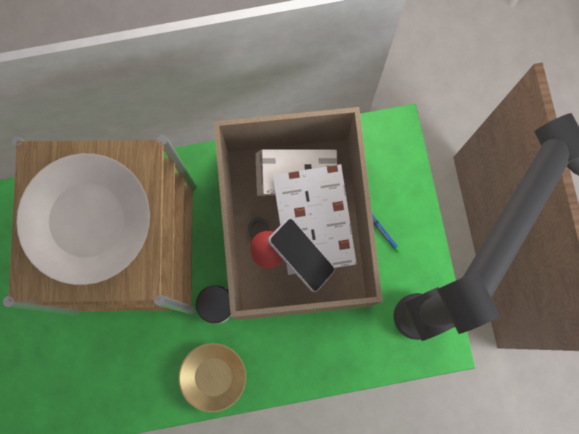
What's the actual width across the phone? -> Around 0.07 m
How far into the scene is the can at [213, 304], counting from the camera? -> Around 1.68 m
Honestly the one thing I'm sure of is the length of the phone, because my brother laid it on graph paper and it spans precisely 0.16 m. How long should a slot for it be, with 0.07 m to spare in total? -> 0.23 m
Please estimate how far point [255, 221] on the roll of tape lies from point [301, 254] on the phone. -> Around 0.24 m
